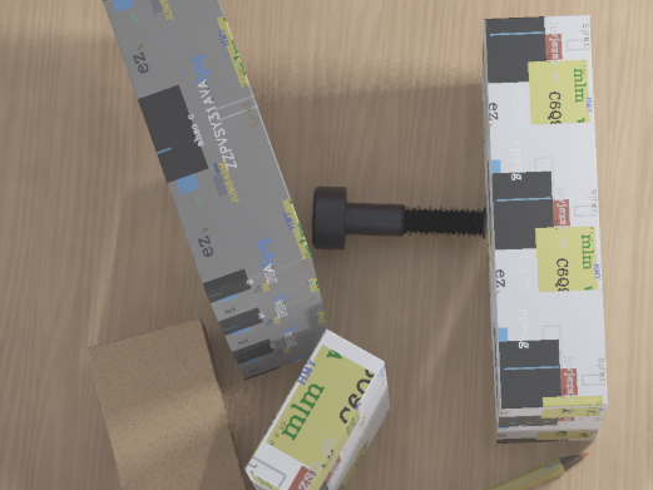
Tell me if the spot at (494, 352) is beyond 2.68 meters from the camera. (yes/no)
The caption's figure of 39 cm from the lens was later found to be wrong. no
